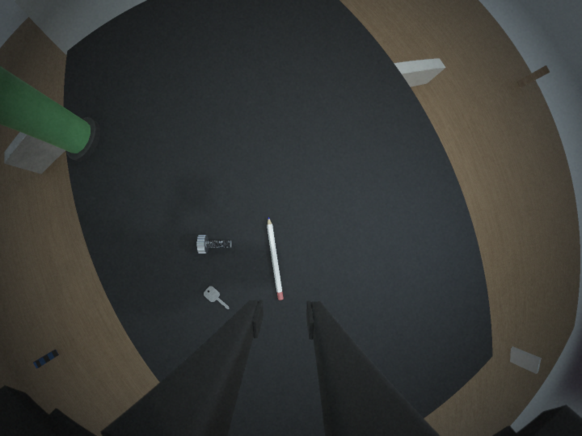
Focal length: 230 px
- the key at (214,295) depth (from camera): 0.338 m
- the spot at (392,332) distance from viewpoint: 0.374 m
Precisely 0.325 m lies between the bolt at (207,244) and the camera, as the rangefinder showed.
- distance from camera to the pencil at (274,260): 0.347 m
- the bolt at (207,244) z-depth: 0.325 m
